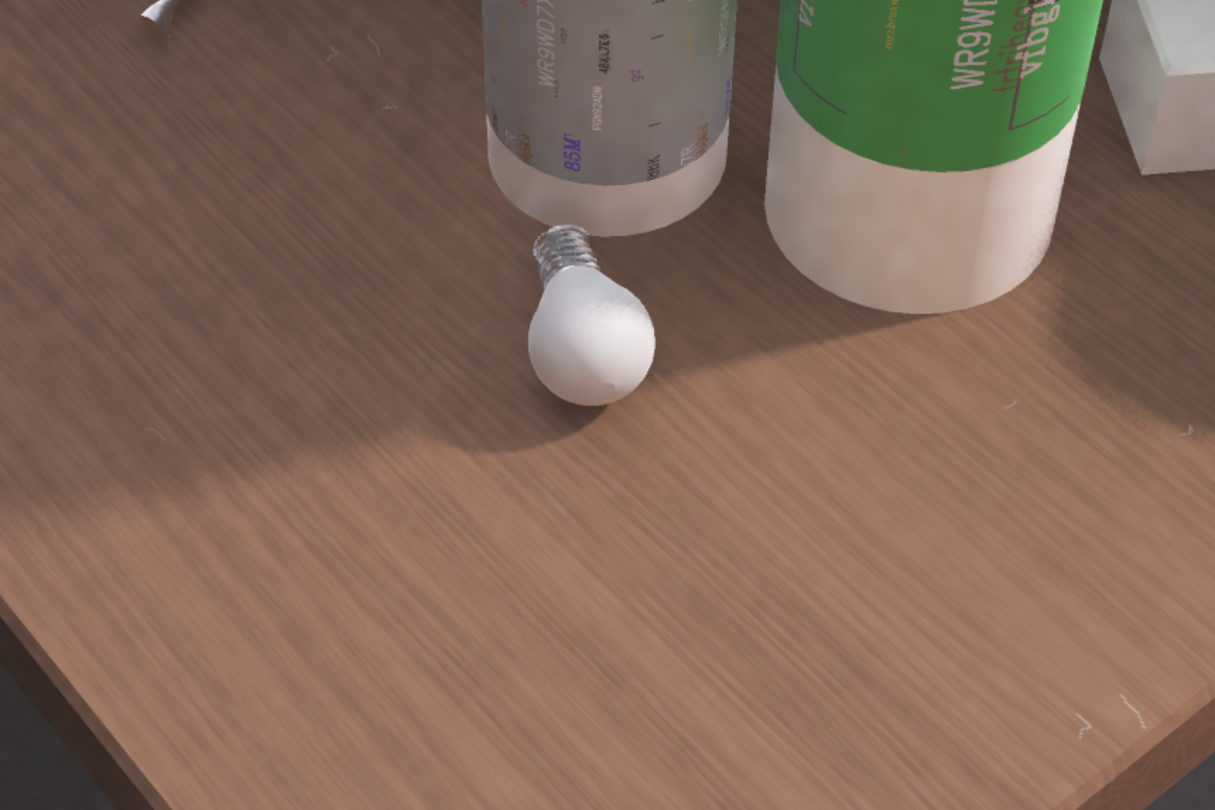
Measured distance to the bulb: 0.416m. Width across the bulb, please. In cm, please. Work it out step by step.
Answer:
Depth ≈ 41.6 cm (as stated)
Opposite edges: (535, 312), (650, 319)
Span in pixels = sqrt((650 - 535)^2 + (319 - 312)^2) = 115 px
Focal length ≈ 2400 px
Physical span = depth * span in pixels / focal length = 41.6 * 115 / 2400 = 2.0 cm
